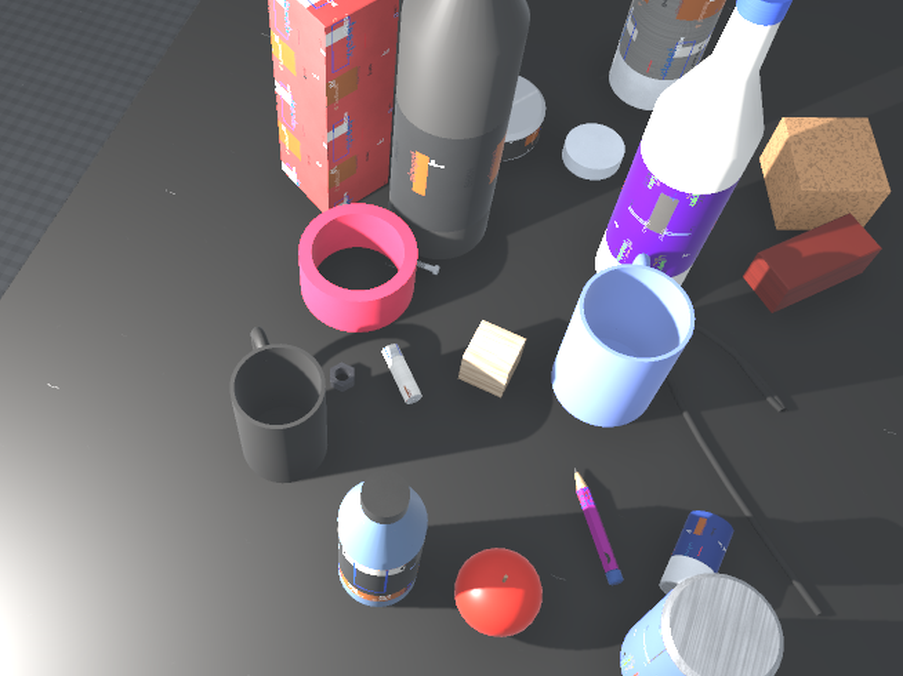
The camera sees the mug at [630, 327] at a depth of 79.6 cm.
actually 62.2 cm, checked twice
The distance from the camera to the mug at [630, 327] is 62.2 cm.
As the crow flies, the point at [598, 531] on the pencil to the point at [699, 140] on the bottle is 22.5 cm.
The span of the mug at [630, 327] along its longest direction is 10.1 cm.
